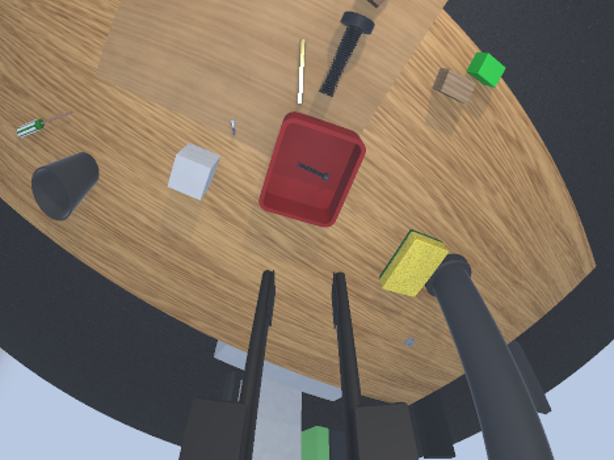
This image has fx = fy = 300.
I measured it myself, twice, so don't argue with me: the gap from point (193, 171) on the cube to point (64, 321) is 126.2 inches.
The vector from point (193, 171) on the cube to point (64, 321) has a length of 126.2 inches.
